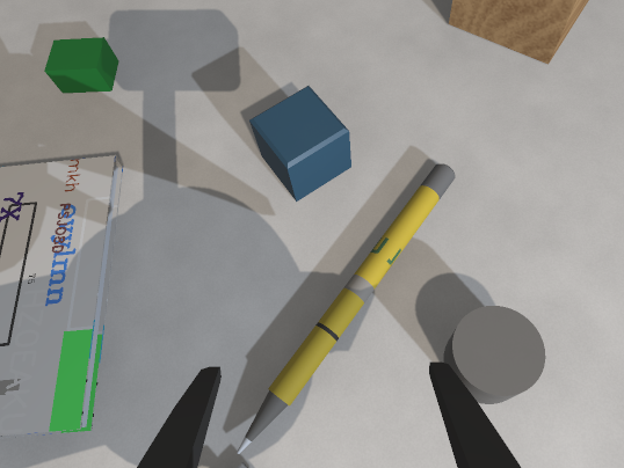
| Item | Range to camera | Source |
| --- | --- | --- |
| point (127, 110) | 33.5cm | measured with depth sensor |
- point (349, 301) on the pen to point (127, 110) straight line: 19.9cm
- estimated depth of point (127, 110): 33.5cm
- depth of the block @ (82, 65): 32.7cm
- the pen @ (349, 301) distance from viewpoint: 25.1cm
